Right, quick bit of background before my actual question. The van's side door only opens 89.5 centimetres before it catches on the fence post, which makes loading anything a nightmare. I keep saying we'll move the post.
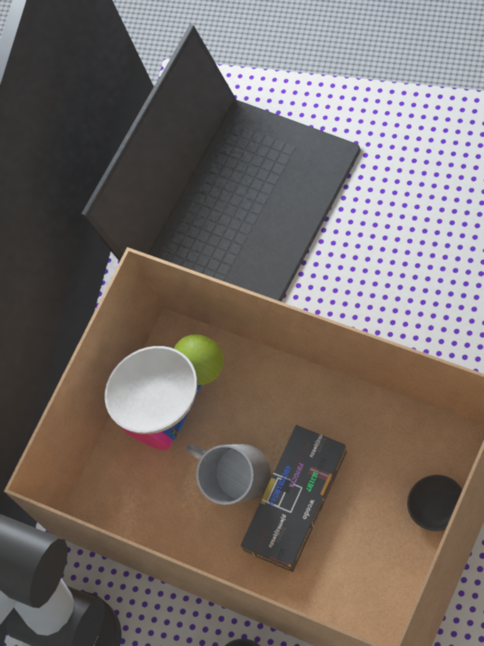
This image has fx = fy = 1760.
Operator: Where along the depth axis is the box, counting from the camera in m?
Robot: ~2.56m
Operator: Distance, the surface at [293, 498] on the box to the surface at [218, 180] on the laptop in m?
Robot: ~0.56m
